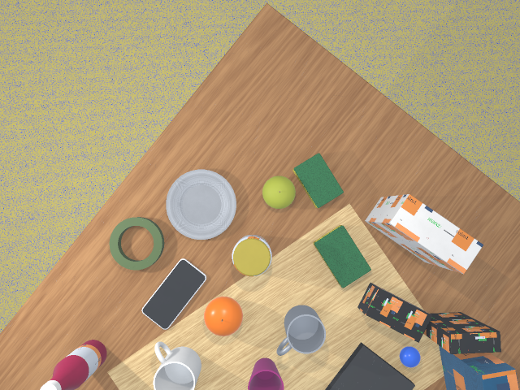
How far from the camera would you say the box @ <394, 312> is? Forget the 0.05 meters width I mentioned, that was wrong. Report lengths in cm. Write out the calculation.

Actual span ≈ 6.2 cm
Opposite edges: (387, 326), (401, 299)
Span in the image = √((401 - 387)² + (326 - 299)²) = 30 px
Focal length ≈ 500 px
Depth = focal length · actual span / span in the image = 500 · 6.2 / 30 = 103.3 cm
